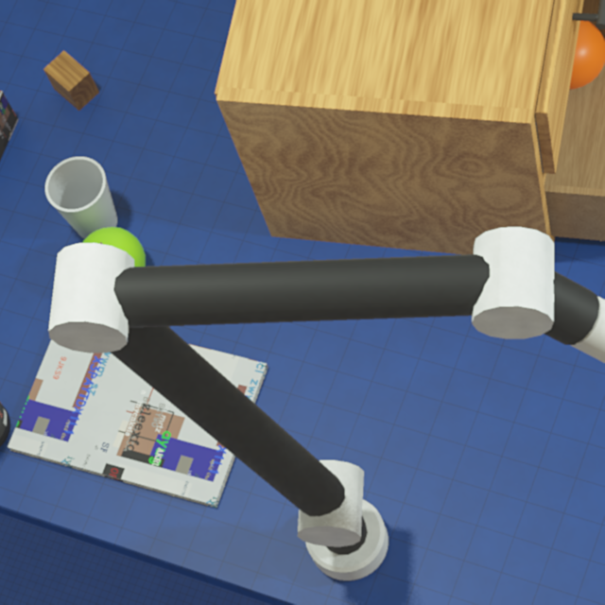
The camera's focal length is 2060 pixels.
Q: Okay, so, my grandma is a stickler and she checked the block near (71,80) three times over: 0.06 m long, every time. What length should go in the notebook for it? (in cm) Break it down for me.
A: Actual size ≈ 6.0 cm (from the question)
No estimate is needed, so the answer is 6.0 cm.
